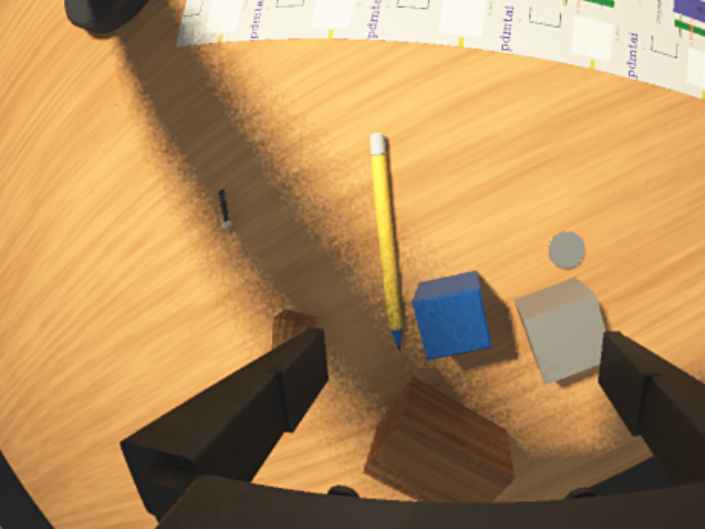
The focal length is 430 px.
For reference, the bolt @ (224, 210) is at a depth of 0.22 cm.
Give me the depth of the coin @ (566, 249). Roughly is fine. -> ~0.19 m
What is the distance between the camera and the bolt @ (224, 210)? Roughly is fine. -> 0.22 cm can't be right. It looks like about 0.22 m.
